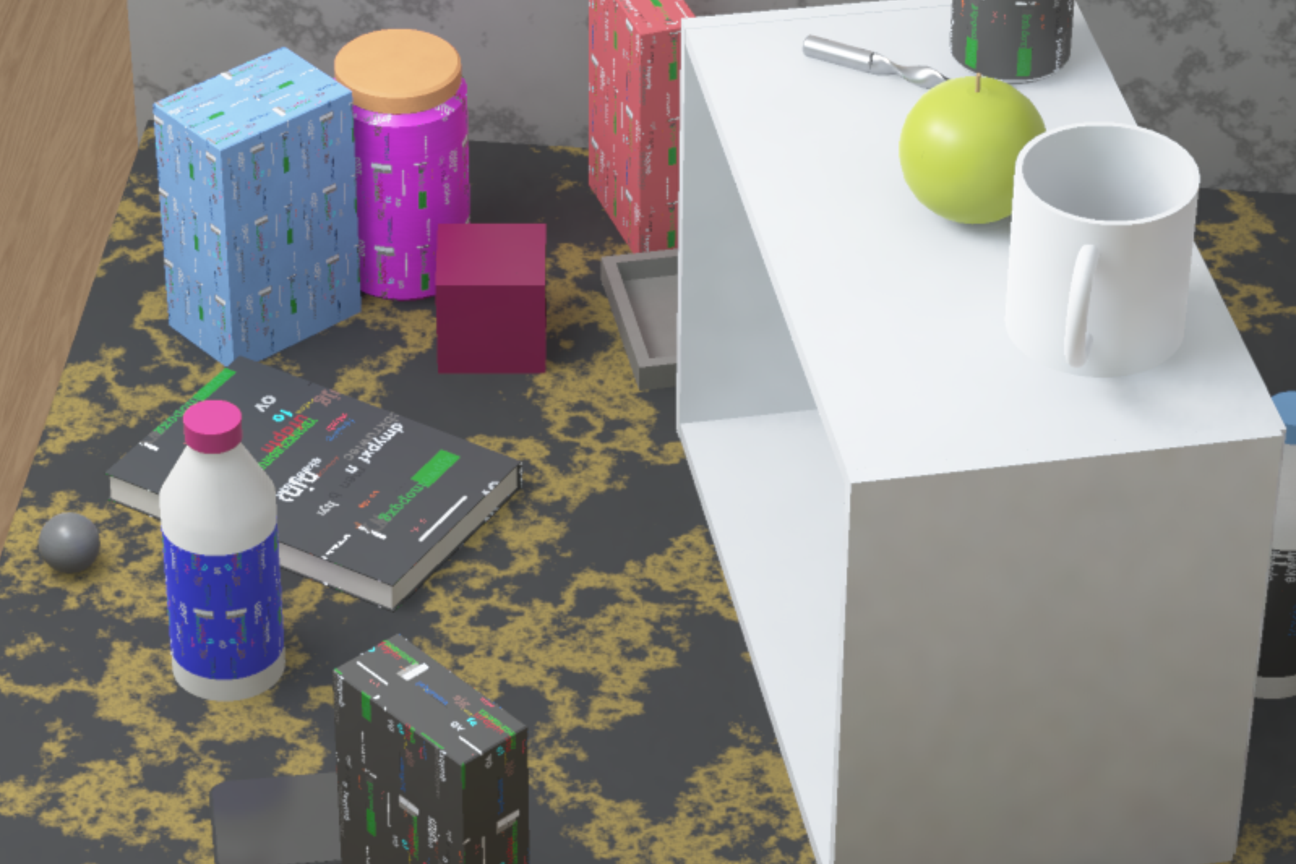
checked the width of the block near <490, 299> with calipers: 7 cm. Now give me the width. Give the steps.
Real size ≈ 7.0 cm (your figure)
No estimate is needed, so the answer is 7.0 cm.
